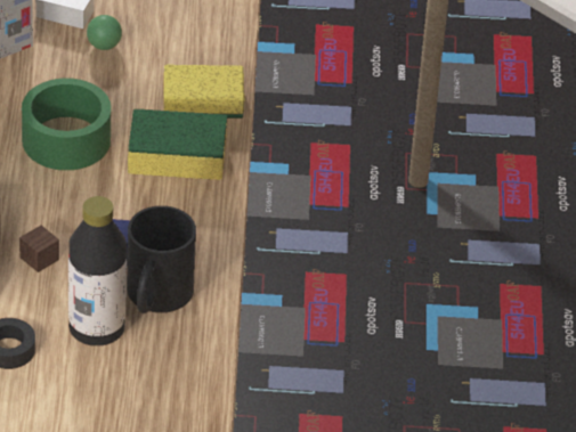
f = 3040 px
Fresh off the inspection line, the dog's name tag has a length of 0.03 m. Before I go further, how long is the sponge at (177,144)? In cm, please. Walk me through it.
Distance from the camera ≈ 323.7 cm
Opposite edges: (129, 140), (225, 147)
Size in the image = √((225 - 129)² + (147 - 140)²) = 96 px
True size = distance from the camera × size in the image / focal length = 323.7 × 96 / 3040 = 10.2 cm
